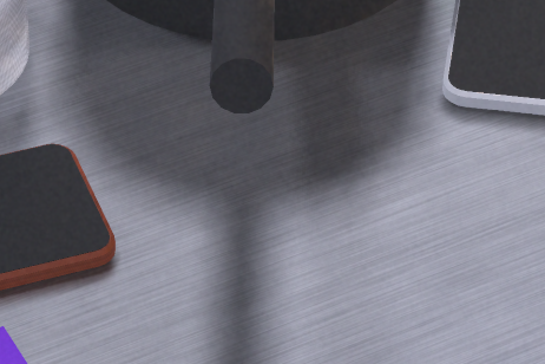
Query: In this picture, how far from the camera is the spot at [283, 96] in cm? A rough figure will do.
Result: 109 cm.
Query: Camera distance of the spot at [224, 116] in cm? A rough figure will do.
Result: 108 cm.
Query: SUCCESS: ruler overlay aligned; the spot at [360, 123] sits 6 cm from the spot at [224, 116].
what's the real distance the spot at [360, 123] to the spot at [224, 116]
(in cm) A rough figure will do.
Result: 6 cm.
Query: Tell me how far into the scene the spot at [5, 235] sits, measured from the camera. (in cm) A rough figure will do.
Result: 110 cm.
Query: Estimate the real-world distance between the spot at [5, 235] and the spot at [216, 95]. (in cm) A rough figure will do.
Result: 15 cm.
